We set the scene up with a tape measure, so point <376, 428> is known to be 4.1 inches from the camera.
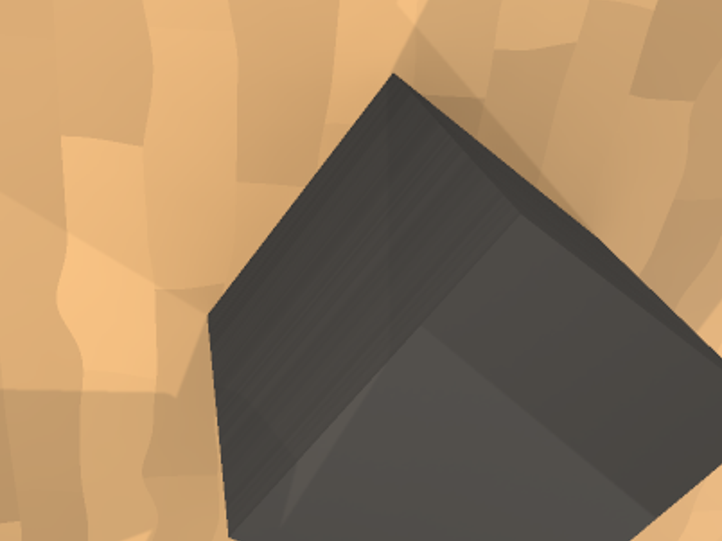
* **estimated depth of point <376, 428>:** 4.1 inches
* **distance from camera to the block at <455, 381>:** 4.1 inches
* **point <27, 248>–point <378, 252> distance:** 2.8 inches
